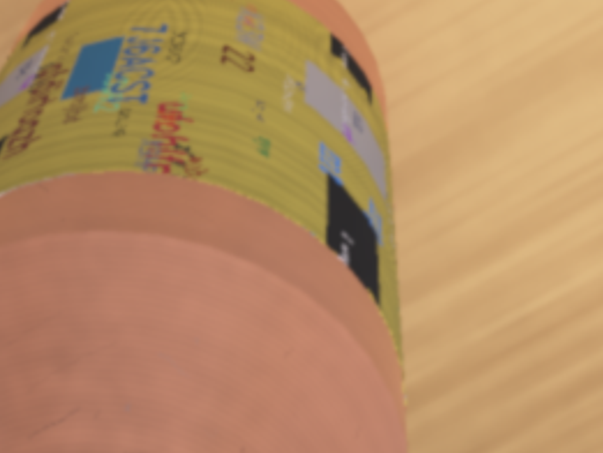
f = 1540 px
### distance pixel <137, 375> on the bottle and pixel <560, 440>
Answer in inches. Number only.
5.5

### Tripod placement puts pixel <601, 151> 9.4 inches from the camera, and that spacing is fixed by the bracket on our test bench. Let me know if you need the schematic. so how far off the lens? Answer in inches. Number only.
9.4

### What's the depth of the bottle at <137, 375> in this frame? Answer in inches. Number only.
5.5

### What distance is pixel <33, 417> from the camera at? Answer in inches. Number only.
5.4

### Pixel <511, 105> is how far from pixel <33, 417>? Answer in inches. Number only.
4.7

